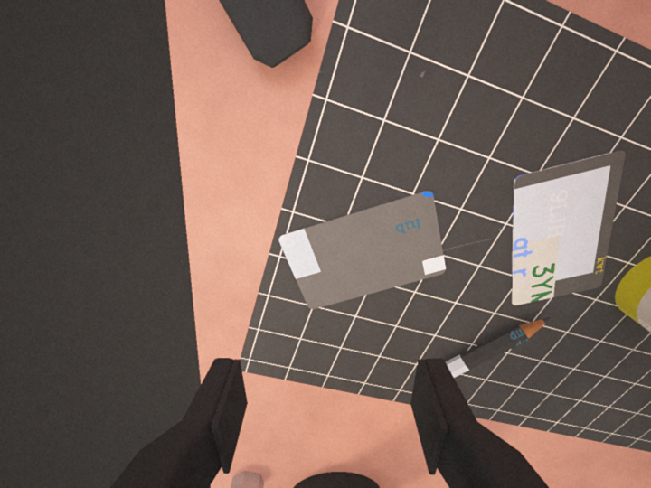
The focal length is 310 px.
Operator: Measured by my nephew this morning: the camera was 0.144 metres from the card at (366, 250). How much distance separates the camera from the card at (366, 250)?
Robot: 0.144 metres
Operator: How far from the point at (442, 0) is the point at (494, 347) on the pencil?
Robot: 0.16 metres
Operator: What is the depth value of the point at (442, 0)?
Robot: 0.102 metres
